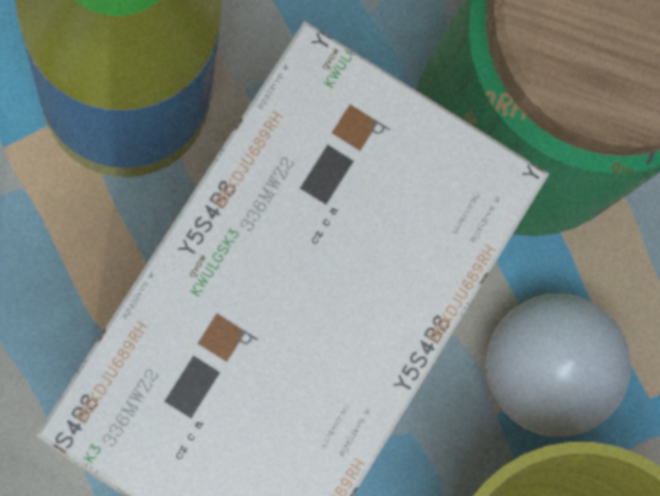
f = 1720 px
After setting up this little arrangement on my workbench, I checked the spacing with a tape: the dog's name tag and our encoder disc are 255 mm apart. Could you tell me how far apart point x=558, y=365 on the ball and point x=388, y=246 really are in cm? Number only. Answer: 14.6
